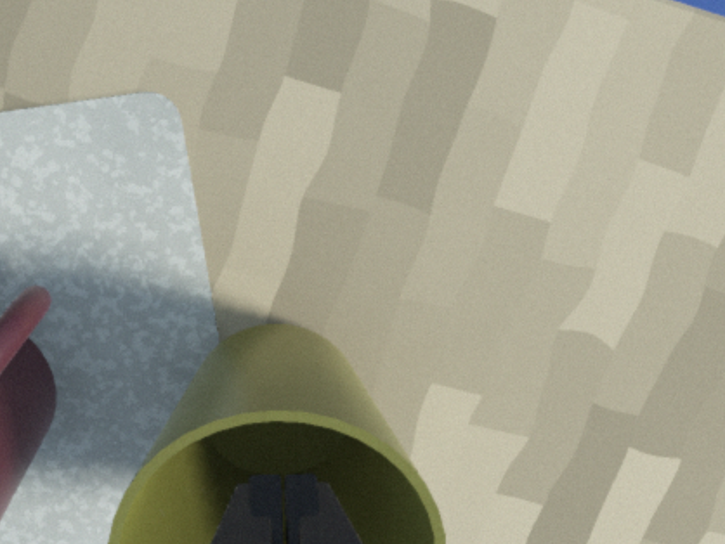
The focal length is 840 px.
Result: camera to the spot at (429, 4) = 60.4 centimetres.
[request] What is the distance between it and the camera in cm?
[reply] 60.4
